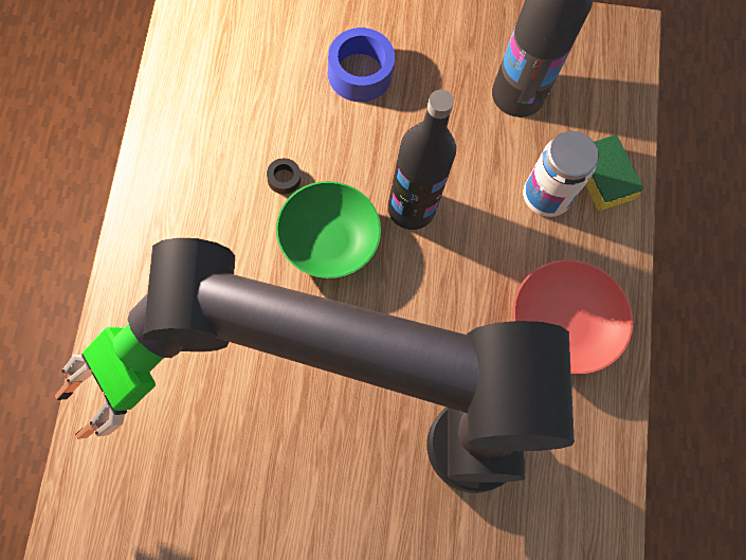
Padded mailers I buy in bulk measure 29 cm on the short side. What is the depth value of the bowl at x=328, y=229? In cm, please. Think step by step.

Real size ≈ 15.7 cm
Endpoints: (276, 229), (380, 229)
Size in the image = 380 - 276 = 104 px
Focal length ≈ 810 px
Distance = focal length × real size / size in the image = 810 × 15.7 / 104 = 122.3 cm
